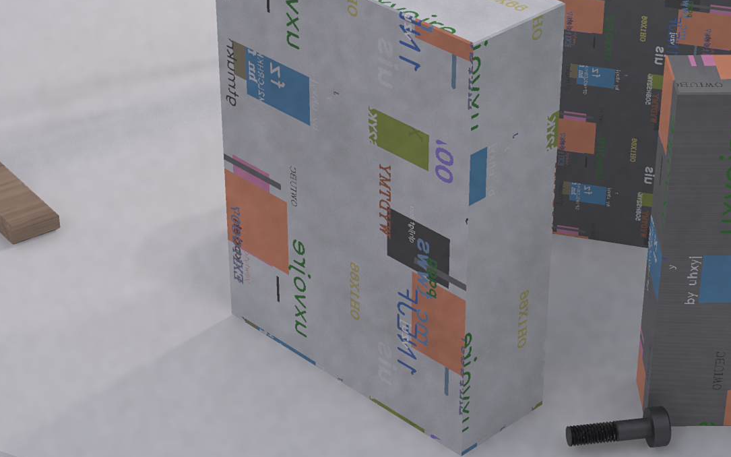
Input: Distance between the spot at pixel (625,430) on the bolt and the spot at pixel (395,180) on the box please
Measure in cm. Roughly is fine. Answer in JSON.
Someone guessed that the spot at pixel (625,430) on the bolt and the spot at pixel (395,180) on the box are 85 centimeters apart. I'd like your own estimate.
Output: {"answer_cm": 16}
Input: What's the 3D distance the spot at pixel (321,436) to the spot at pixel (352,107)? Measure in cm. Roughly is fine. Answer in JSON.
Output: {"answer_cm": 16}
